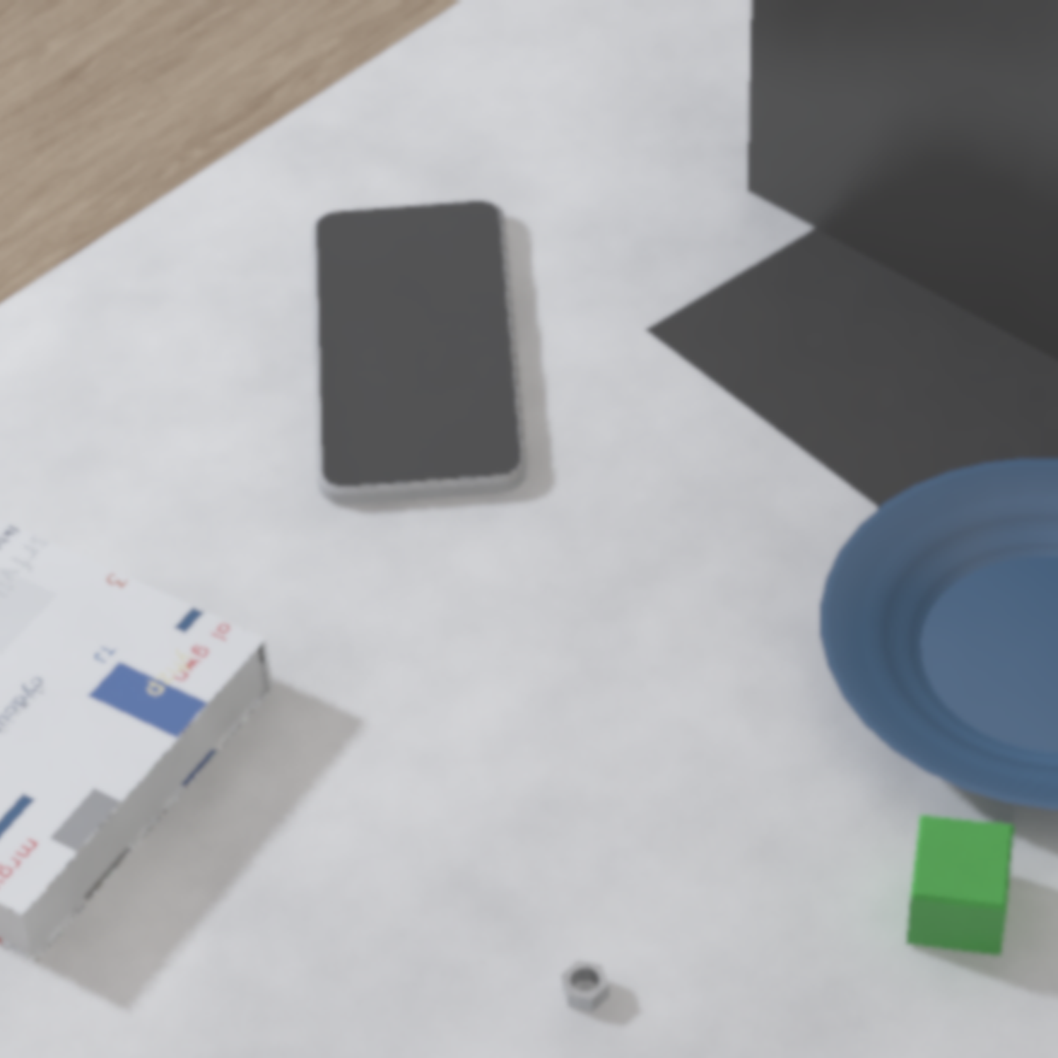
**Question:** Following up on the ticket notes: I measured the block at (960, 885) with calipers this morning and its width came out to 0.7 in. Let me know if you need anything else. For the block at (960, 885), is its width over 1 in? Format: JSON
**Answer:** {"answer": false}

